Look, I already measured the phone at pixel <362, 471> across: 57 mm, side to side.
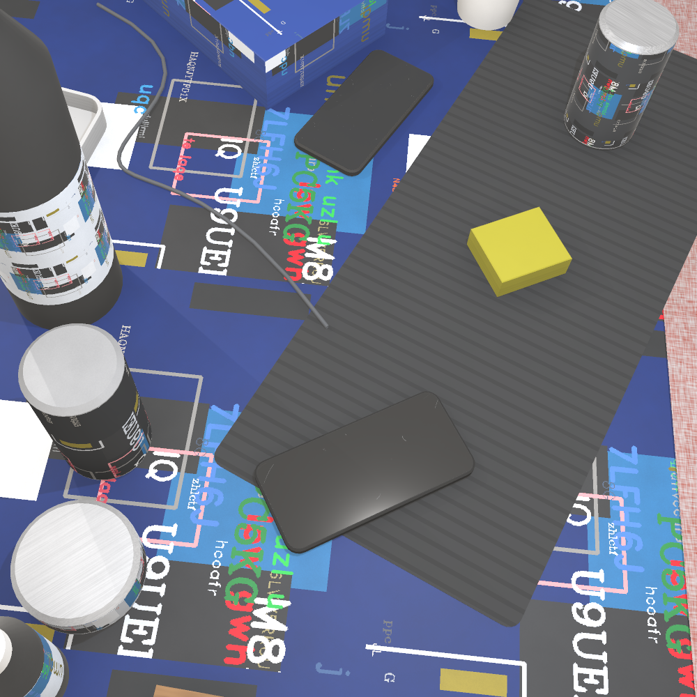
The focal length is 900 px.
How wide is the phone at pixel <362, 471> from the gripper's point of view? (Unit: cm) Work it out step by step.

Physical size = 5.7 cm (as stated)
Answer: 5.7 cm
